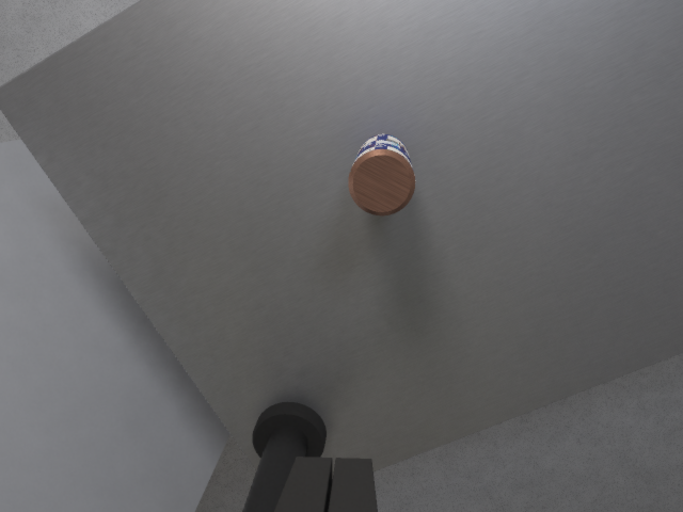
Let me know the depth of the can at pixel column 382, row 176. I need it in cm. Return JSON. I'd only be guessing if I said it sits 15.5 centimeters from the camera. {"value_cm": 38.3}
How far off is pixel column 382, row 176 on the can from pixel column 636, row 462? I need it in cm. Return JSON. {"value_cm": 159.7}
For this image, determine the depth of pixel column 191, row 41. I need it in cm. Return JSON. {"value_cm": 49.2}
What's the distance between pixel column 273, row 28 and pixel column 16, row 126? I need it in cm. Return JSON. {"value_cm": 28.8}
